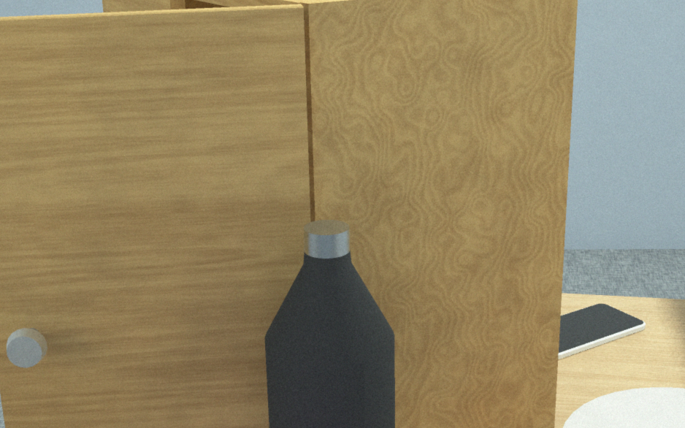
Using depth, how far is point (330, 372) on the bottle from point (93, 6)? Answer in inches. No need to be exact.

As the crow flies, point (330, 372) on the bottle to point (93, 6) is 125 inches.

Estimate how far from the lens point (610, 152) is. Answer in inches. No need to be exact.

Along the camera's viewing axis, point (610, 152) is 142 inches out.

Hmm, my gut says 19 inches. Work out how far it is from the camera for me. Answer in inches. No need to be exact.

The camera sees point (610, 152) at a depth of 142 inches.

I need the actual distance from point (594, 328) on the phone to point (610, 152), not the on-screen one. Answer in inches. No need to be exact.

The Euclidean distance from point (594, 328) on the phone to point (610, 152) measures 102 inches.

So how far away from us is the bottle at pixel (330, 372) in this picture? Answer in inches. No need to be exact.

The bottle at pixel (330, 372) is at a depth of 23 inches.

